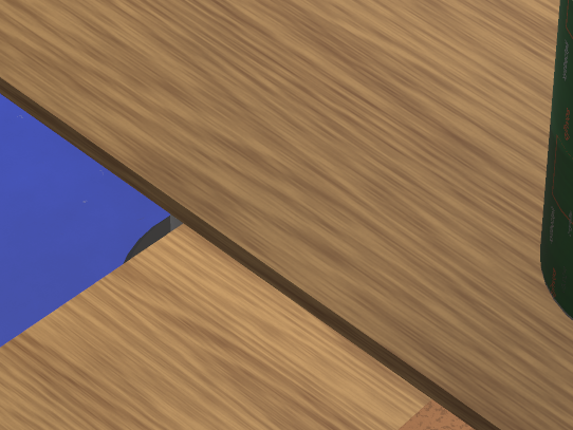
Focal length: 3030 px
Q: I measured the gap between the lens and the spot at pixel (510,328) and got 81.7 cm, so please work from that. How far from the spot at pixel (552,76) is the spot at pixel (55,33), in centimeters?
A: 14.9 cm
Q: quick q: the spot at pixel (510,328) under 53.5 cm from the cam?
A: no
